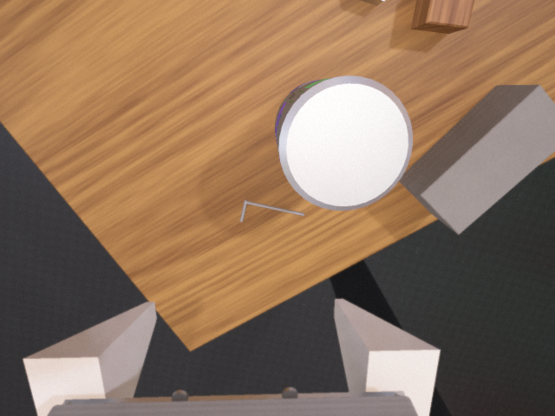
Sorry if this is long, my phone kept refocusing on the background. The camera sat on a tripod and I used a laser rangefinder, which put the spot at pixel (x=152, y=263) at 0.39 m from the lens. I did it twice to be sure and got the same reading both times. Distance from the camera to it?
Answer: 0.39 m
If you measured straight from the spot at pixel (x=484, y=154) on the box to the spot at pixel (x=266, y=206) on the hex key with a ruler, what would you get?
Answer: 0.199 m
